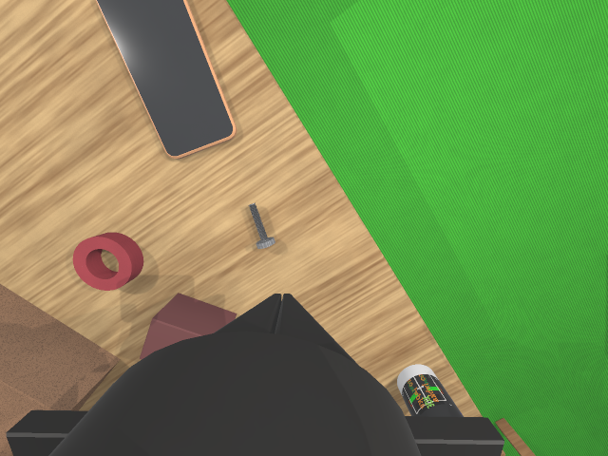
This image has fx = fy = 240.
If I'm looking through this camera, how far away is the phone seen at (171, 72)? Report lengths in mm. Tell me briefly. Approximately 214 millimetres.
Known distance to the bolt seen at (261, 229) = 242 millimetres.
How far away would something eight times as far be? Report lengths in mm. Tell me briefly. That comes to 1936 millimetres.
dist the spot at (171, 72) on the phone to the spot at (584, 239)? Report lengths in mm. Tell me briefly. It comes to 1421 millimetres.
